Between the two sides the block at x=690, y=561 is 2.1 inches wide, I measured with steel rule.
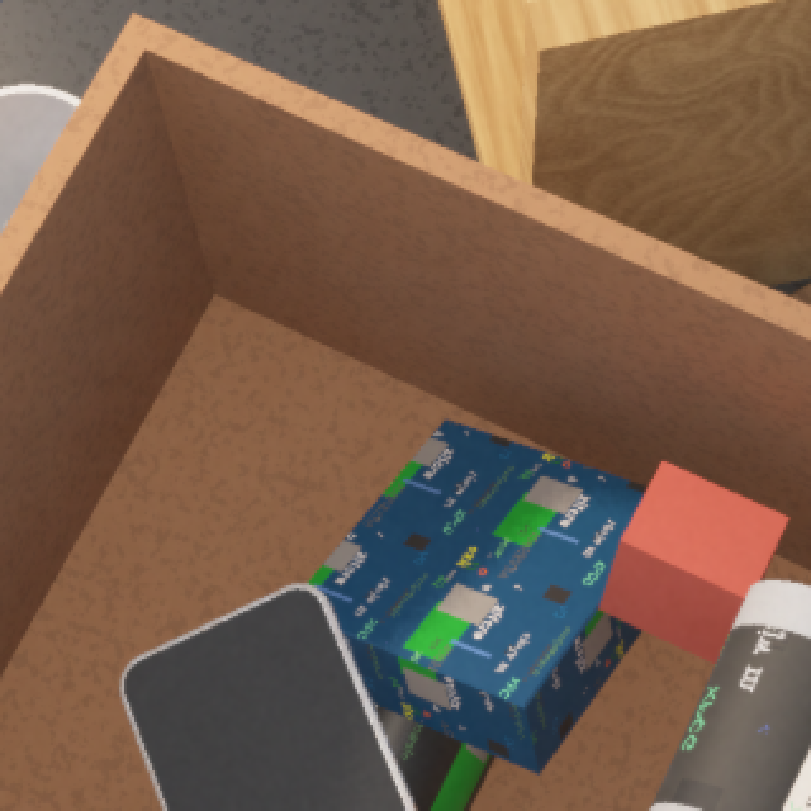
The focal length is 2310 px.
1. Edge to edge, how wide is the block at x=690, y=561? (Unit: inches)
2.1 inches
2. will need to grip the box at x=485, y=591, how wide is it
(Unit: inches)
~5.3 inches
